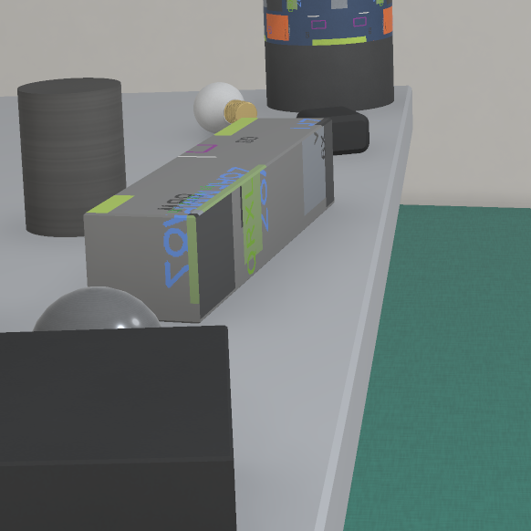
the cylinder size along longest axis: 71 millimetres
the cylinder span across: 45 millimetres
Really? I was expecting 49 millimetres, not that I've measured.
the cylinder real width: 45 millimetres
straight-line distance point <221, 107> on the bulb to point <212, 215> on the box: 356 millimetres
